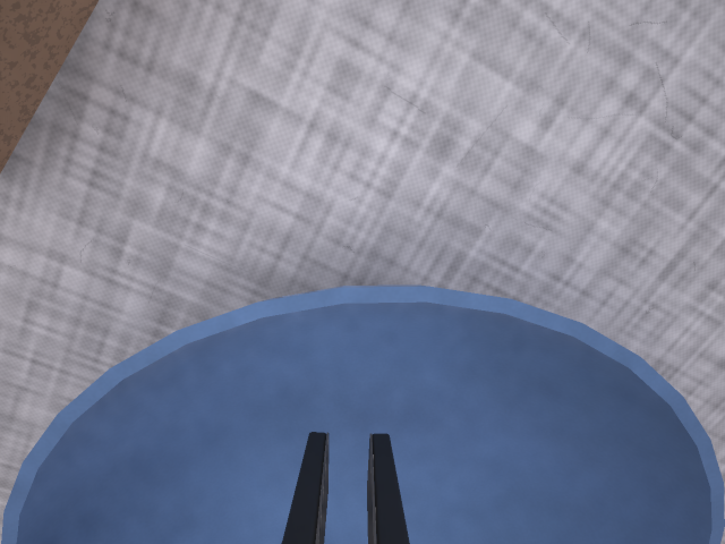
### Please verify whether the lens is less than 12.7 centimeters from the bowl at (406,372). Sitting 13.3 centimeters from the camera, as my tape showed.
Nope

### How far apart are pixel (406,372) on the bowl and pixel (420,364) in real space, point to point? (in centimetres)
0.6 centimeters

